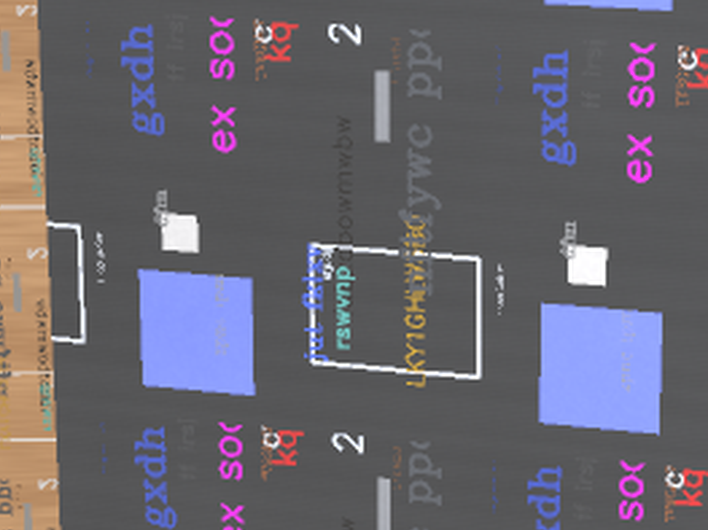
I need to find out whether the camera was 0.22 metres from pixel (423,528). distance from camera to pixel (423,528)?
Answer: 0.401 metres
